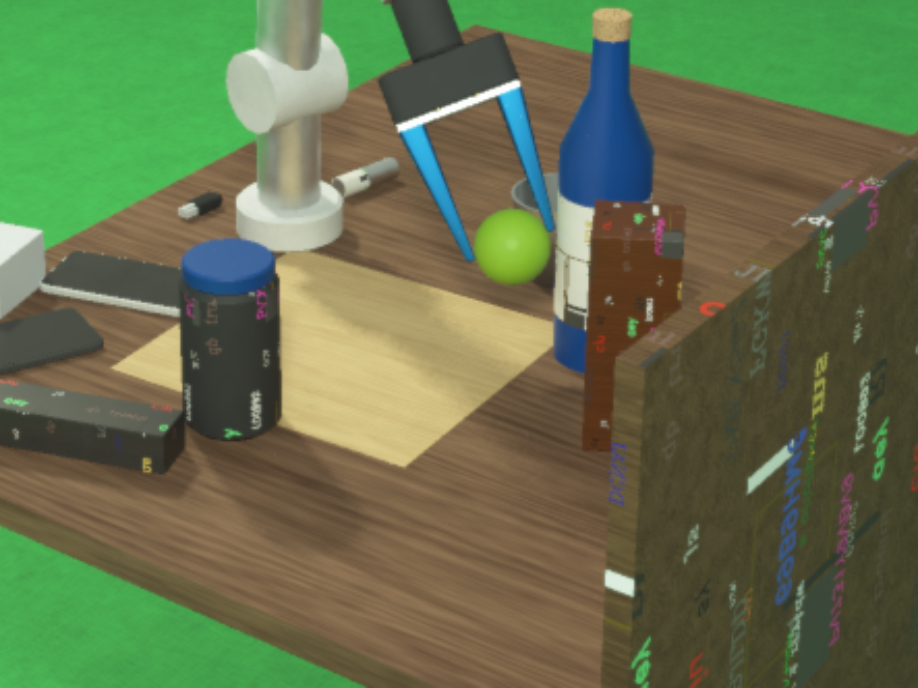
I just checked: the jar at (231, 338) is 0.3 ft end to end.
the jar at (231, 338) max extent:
0.3 ft
